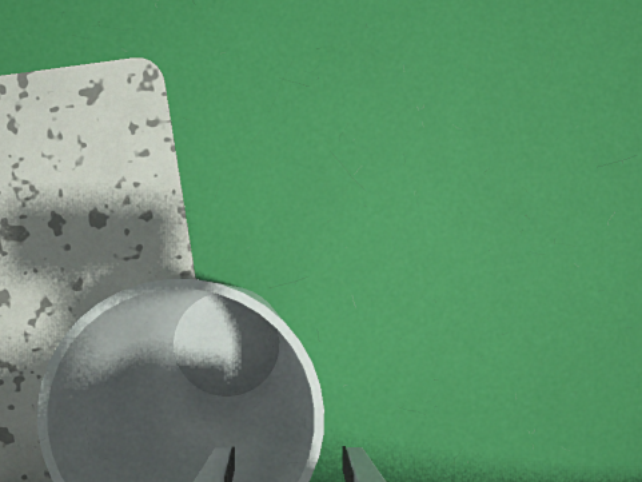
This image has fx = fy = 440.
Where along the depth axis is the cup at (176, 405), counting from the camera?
approximately 20.4cm
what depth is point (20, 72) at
approximately 22.7cm
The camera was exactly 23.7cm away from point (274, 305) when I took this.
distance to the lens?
23.7cm
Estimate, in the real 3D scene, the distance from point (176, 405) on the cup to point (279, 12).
approximately 20.6cm
